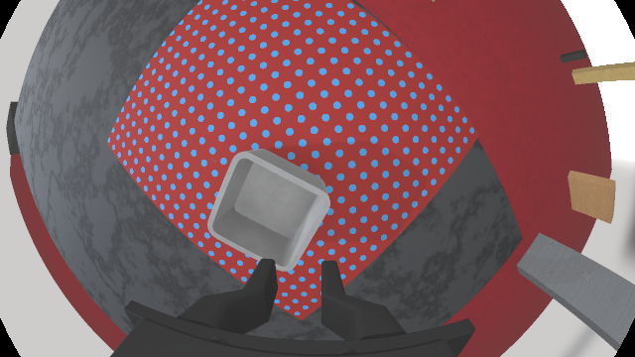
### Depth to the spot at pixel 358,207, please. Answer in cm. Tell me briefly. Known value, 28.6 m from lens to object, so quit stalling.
That 28.6 m doesn't fit this picture. I'd estimate 28.6 cm.

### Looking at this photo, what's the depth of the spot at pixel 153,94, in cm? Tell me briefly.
The depth is 24.7 cm.

